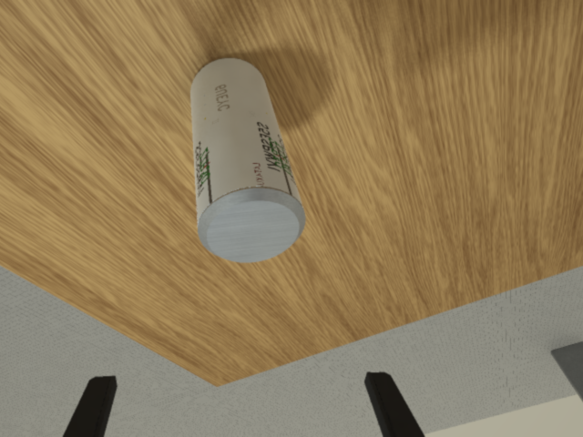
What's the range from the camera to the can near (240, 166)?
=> Approx. 18.9 centimetres.
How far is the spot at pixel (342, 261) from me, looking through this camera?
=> Approx. 46.5 centimetres.
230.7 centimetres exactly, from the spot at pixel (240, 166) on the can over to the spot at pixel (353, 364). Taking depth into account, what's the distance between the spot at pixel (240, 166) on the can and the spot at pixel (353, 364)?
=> 230.7 centimetres.
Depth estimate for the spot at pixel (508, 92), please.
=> Approx. 31.5 centimetres.
